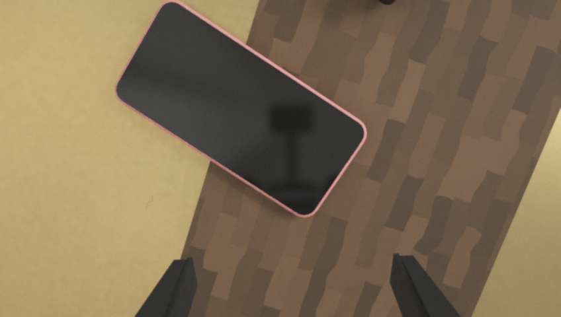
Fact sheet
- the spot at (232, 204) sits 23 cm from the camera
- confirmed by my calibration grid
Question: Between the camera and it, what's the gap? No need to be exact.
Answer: 23 cm

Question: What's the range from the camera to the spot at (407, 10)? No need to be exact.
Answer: 21 cm

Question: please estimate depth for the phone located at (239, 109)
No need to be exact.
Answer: 21 cm

